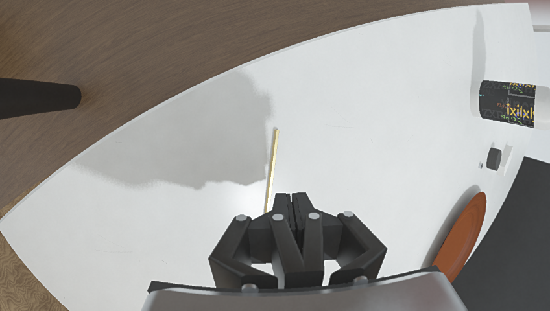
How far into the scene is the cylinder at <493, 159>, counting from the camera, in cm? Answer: About 29.7 centimetres
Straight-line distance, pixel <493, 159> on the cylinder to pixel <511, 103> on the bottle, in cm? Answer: About 17.3 centimetres
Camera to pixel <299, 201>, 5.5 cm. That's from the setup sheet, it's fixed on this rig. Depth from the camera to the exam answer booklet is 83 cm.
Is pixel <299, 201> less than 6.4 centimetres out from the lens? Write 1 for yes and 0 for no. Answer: 1
